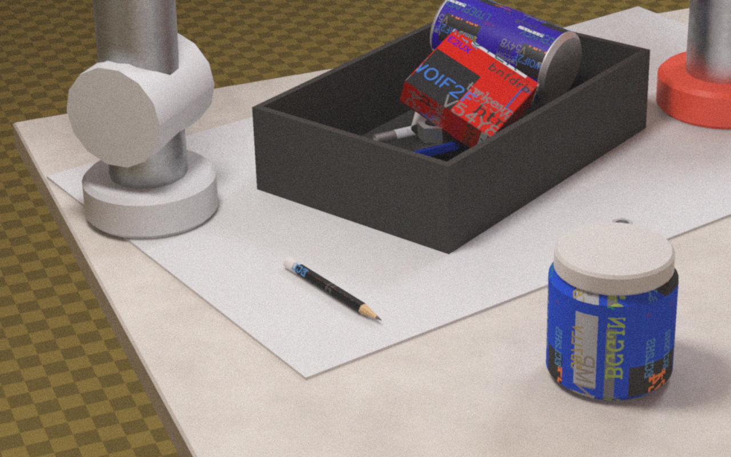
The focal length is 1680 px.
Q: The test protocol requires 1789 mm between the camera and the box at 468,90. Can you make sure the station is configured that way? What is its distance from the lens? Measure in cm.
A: 136.4
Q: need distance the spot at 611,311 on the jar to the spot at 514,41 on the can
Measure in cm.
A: 41.8
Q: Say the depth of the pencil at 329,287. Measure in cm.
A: 124.1
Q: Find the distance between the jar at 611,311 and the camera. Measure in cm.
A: 107.6
